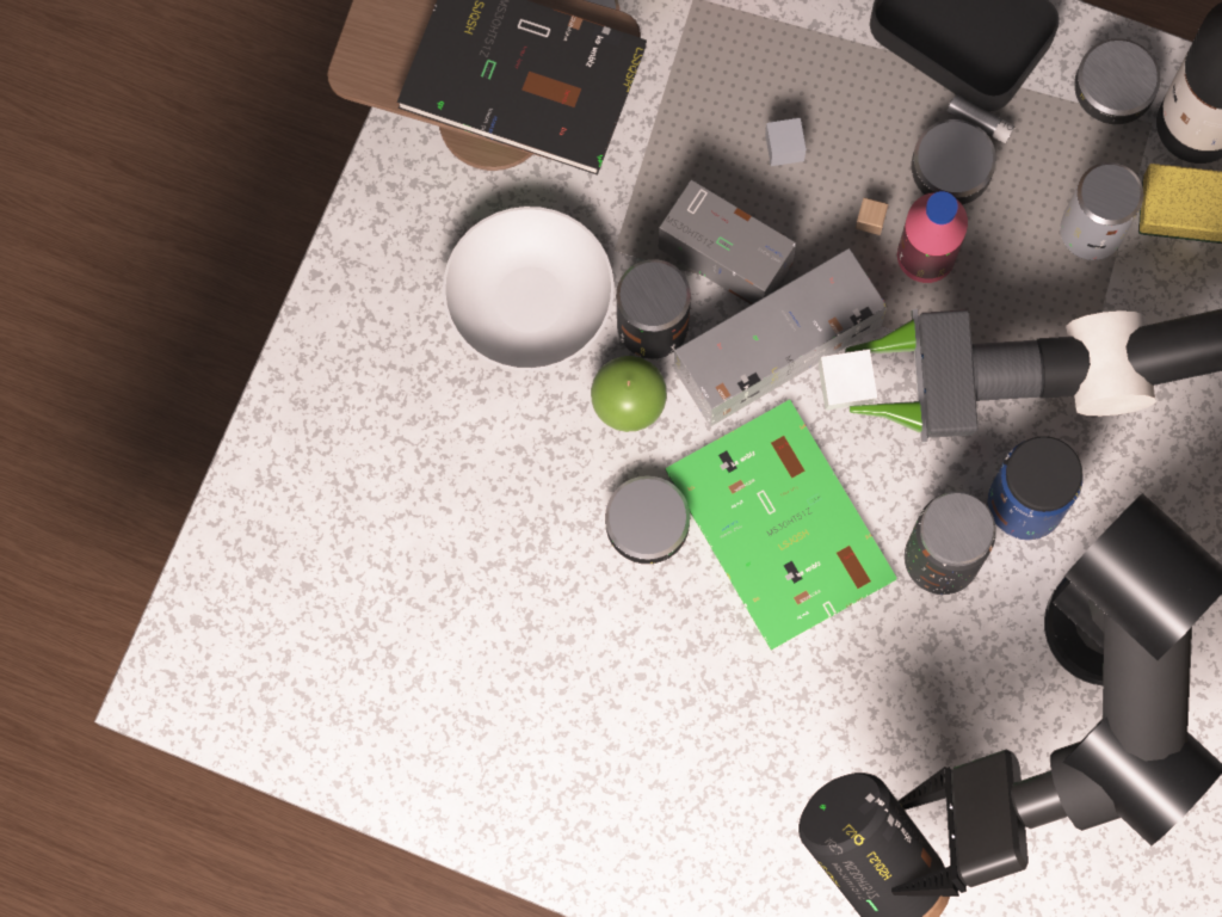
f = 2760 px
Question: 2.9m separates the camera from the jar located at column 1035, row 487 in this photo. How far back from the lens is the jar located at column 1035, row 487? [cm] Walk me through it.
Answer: Depth ≈ 290.0 cm (given)
No estimate is needed, so the answer is 290.0 cm.
